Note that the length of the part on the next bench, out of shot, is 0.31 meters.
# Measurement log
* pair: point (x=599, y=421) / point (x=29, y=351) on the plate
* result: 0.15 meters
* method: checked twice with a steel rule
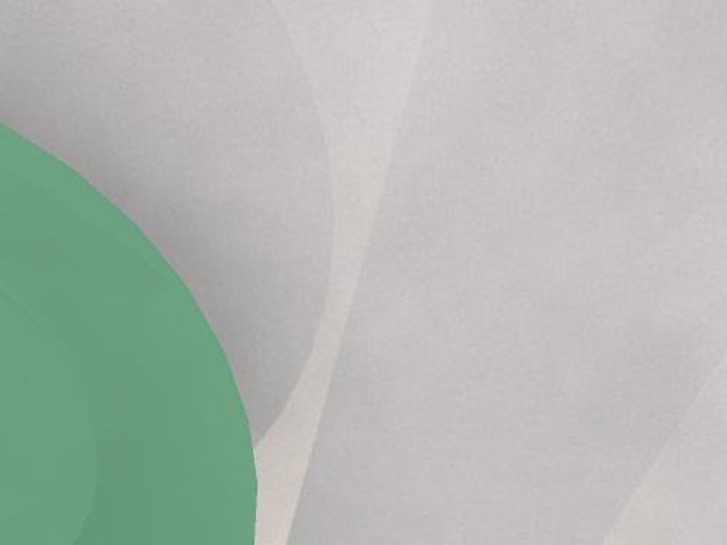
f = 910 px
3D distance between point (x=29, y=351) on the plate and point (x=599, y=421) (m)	0.15
